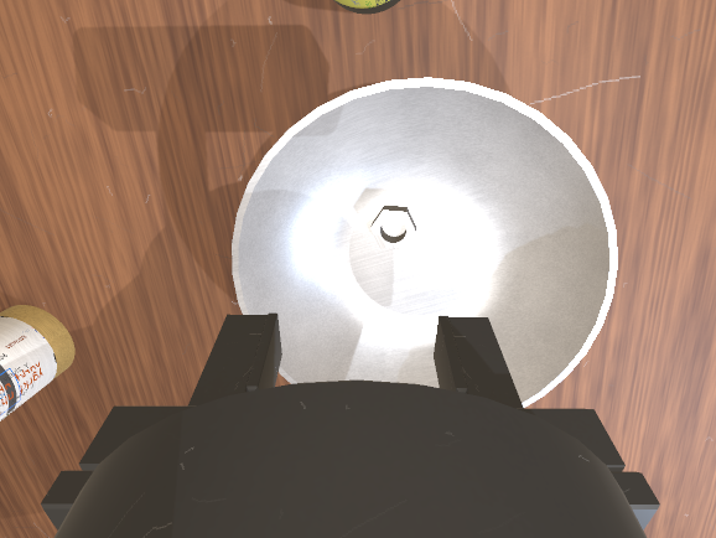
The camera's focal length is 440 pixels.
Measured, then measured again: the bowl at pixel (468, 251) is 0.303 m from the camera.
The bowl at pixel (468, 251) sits 0.303 m from the camera.
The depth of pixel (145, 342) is 0.377 m.
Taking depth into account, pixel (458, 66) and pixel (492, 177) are 0.071 m apart.
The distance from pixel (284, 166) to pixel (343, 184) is 0.047 m.
